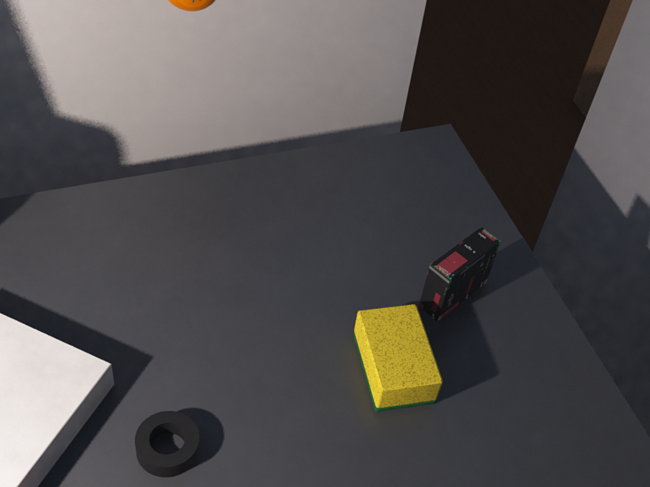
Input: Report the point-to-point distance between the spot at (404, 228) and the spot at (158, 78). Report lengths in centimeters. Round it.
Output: 37
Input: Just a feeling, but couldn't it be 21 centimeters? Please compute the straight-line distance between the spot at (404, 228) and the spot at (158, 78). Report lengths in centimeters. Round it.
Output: 37
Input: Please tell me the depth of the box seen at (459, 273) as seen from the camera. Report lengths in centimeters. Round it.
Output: 92
